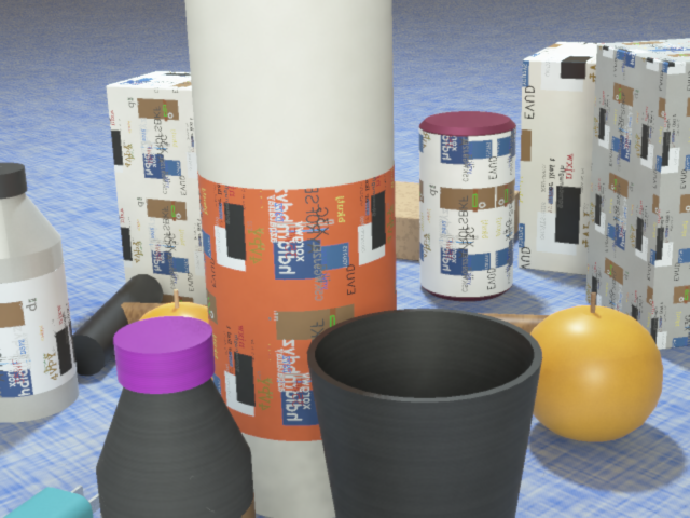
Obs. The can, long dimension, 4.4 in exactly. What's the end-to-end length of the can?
4.4 in
